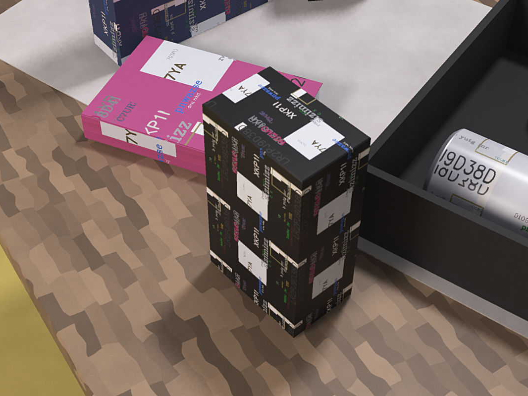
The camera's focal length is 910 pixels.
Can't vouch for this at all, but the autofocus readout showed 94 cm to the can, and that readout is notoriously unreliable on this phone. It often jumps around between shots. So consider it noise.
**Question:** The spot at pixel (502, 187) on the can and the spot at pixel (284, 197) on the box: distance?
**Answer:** 19.7 cm.

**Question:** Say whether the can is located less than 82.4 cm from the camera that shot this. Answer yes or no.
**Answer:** Yes.

